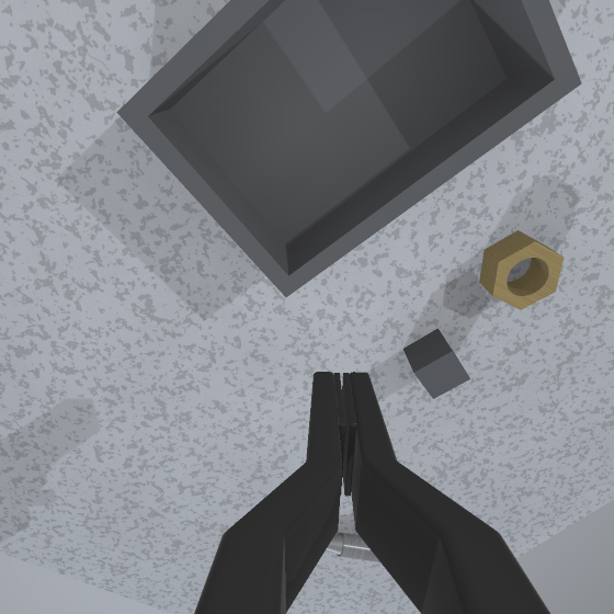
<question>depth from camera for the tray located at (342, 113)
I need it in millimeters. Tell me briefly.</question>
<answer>Roughly 186 mm.</answer>
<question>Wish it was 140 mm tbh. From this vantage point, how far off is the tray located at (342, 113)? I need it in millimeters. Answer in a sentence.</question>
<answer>Its depth is about 186 mm.</answer>
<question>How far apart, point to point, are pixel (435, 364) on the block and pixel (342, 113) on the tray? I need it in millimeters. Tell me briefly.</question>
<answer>Just about 131 mm.</answer>
